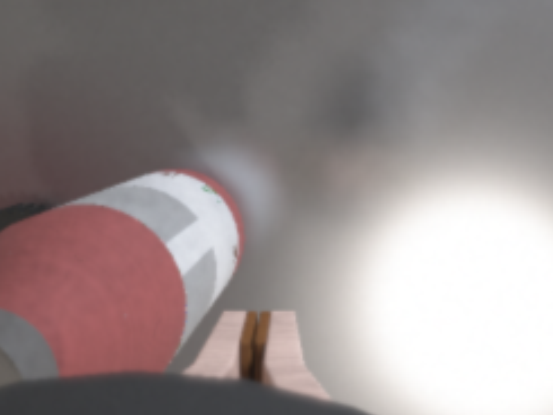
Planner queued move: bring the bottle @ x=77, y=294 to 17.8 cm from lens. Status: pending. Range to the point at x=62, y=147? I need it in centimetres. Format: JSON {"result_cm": 30.3}
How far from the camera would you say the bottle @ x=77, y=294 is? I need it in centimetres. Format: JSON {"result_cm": 16.6}
